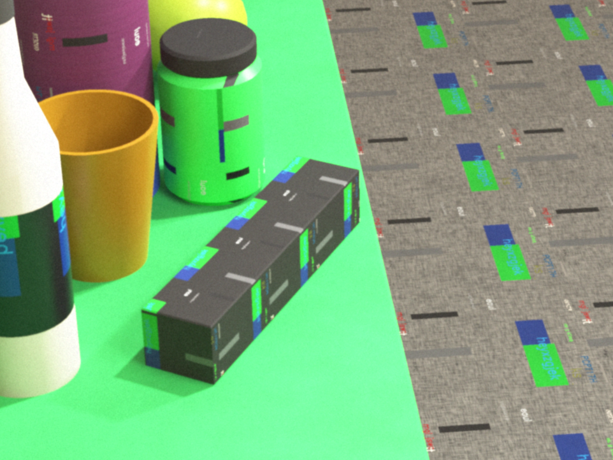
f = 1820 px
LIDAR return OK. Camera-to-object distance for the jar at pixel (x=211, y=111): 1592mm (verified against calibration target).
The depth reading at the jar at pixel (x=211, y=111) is 1592mm.
